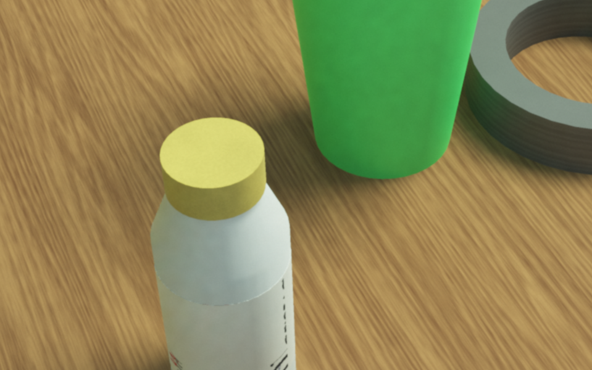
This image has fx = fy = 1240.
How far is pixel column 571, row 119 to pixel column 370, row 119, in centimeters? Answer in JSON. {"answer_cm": 8.1}
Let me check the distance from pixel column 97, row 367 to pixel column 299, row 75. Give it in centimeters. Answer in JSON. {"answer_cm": 17.5}
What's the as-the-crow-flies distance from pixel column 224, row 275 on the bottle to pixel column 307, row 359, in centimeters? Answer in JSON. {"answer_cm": 8.3}
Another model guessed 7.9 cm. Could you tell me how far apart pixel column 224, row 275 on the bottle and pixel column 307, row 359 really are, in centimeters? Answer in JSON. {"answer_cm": 8.3}
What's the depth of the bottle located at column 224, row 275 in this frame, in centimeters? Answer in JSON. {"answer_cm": 36.2}
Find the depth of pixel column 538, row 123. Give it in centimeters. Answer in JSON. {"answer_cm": 48.9}
